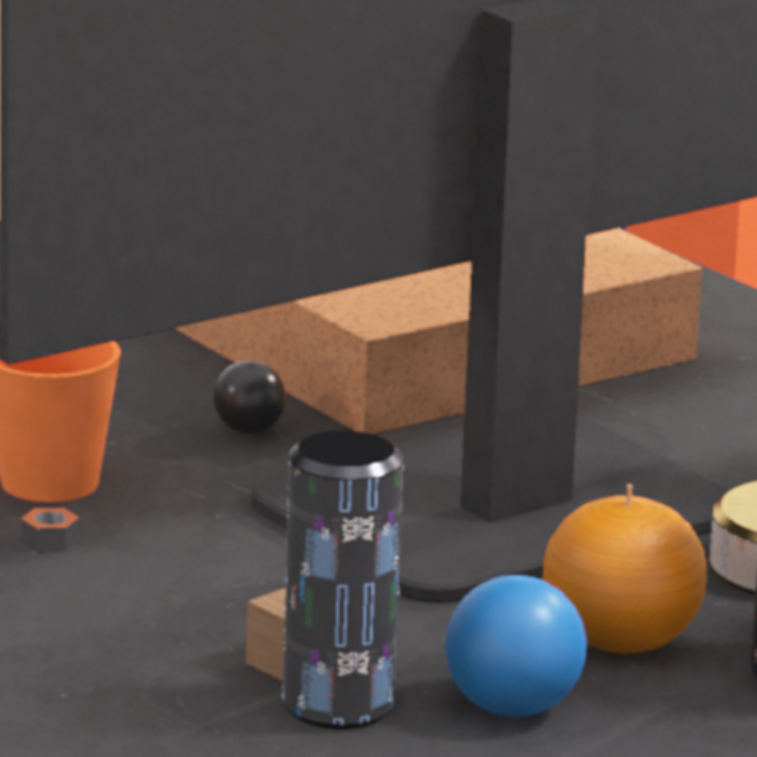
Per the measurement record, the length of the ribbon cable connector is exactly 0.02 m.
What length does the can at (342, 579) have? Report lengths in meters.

0.14 m

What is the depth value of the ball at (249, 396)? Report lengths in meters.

2.41 m

